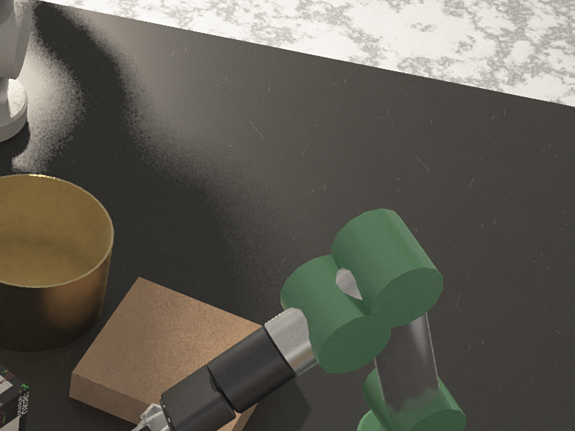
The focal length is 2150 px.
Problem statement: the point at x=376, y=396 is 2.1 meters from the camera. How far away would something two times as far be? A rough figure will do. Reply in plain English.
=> Going by the figure you gave, it's 4.2 meters.
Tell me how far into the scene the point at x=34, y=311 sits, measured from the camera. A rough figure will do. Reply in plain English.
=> 2.1 meters.
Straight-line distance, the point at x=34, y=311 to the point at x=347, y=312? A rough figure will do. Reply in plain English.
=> 0.4 meters
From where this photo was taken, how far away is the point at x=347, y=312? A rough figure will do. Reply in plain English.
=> 1.9 meters.
